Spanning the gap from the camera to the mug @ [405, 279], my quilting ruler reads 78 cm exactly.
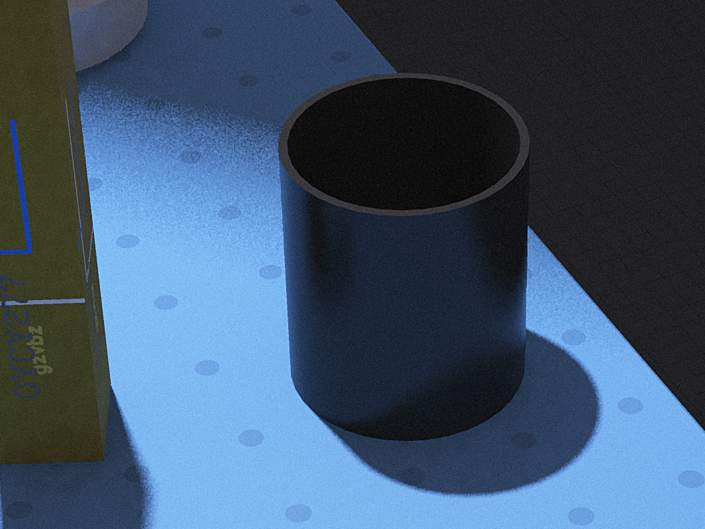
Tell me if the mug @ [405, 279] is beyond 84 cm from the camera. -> no
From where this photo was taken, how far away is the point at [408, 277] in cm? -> The camera is 78 cm from the point at [408, 277].
